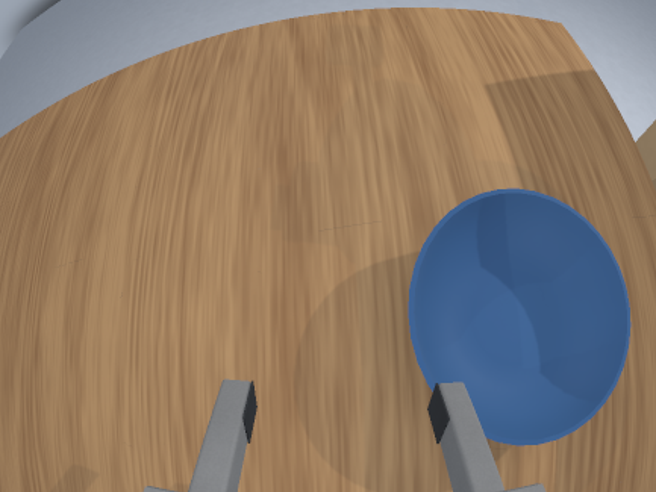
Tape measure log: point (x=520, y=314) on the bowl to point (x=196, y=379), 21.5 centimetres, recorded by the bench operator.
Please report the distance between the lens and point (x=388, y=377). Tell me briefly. Seen from the camera, point (x=388, y=377) lies at a depth of 19 centimetres.
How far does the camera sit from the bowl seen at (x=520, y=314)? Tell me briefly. Along the camera's viewing axis, the bowl seen at (x=520, y=314) is 18.8 centimetres out.
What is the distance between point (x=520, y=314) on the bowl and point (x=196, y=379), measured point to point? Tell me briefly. Measured point to point, point (x=520, y=314) on the bowl and point (x=196, y=379) are 21.5 centimetres apart.
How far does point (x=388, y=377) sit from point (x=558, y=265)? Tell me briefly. Going straight from point (x=558, y=265) to point (x=388, y=377) covers 13.4 centimetres.
